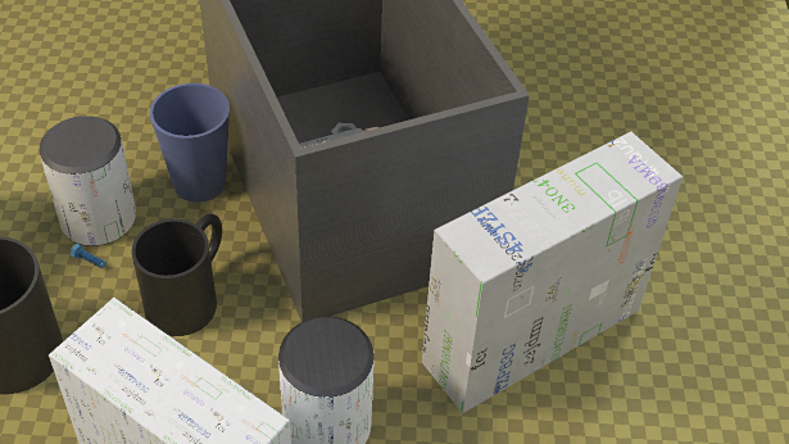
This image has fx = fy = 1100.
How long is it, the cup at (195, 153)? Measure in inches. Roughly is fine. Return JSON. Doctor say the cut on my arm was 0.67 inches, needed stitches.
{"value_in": 5}

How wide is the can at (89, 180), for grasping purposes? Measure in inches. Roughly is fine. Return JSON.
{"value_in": 3}

